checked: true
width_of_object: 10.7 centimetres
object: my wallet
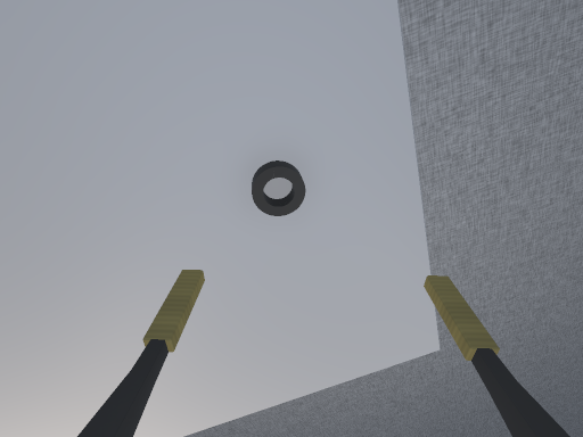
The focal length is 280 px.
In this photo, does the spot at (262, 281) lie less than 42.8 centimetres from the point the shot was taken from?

Yes.

